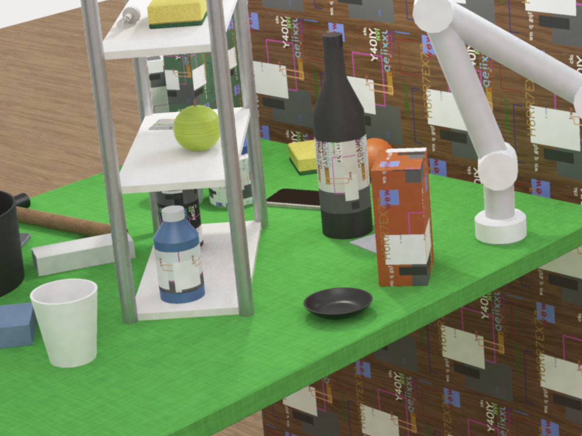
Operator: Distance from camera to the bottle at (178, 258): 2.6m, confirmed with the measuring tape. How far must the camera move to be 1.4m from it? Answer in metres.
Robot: 1.2m.
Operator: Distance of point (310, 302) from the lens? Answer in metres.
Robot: 2.57m.
